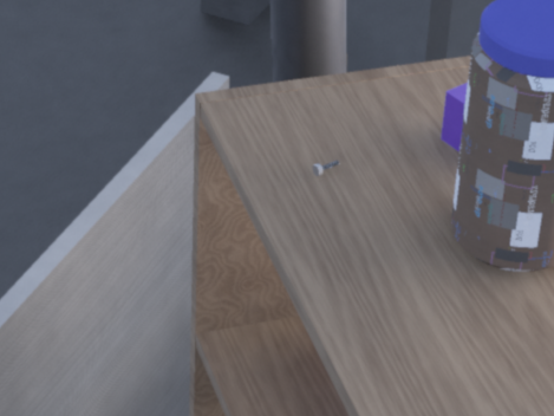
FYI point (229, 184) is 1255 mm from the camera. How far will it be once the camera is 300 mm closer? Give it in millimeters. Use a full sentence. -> Going by the figure you gave, it's 955 mm.
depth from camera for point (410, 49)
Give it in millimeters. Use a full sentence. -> The camera is separated from point (410, 49) by 3846 mm.
